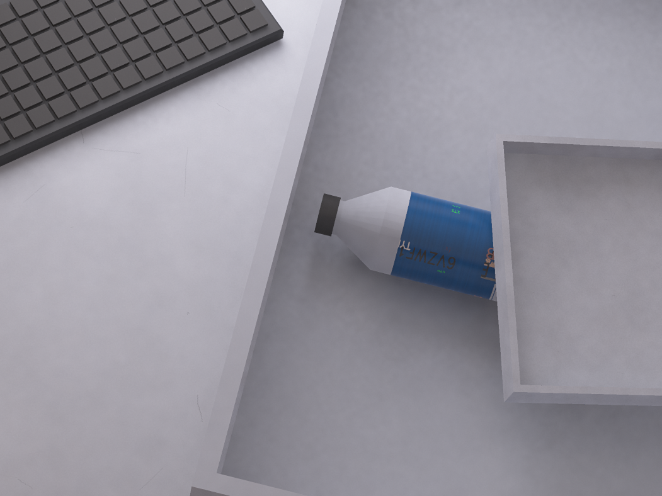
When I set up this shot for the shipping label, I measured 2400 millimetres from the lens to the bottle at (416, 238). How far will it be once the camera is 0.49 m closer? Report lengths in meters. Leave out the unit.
1.91
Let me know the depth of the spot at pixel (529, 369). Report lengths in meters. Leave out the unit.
2.35
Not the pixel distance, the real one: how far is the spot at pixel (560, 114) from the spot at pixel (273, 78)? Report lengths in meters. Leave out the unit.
0.29
